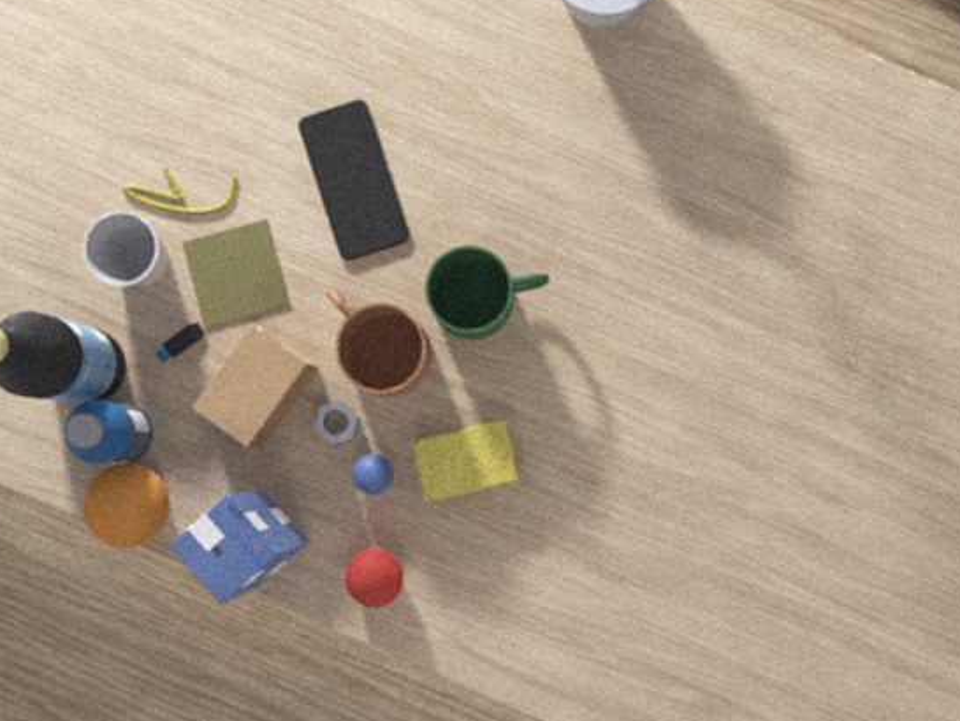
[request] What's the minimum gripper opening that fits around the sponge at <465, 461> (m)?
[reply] 0.06
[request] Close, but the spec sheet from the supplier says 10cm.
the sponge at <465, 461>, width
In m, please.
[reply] 0.1
